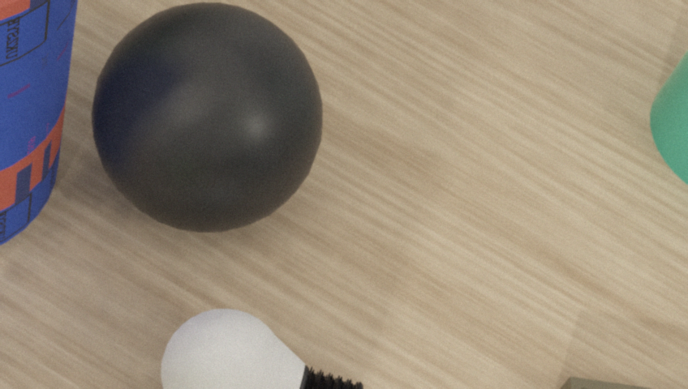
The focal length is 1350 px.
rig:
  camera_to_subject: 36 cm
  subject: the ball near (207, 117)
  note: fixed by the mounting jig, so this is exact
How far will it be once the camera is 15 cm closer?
21 cm.

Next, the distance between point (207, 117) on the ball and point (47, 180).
About 5.7 cm.

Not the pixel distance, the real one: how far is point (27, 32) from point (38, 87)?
About 2.6 cm.

